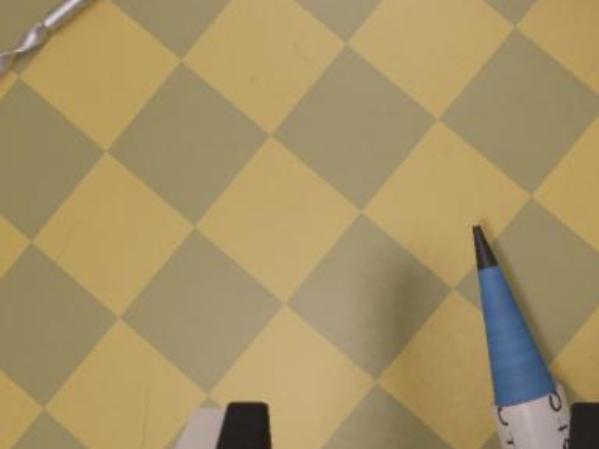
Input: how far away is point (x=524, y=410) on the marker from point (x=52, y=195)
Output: 13 cm.
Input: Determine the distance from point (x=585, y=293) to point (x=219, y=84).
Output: 10.6 cm.
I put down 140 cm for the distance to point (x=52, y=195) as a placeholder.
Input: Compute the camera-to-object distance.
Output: 26.2 cm.
